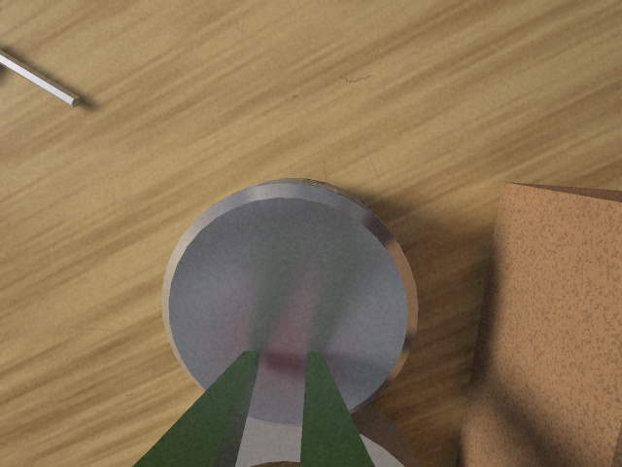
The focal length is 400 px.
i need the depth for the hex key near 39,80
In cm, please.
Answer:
15
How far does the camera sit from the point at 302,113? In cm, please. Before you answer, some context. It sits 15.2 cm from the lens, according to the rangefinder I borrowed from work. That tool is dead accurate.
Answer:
15.2
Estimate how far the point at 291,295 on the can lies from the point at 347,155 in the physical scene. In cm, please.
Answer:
5.9
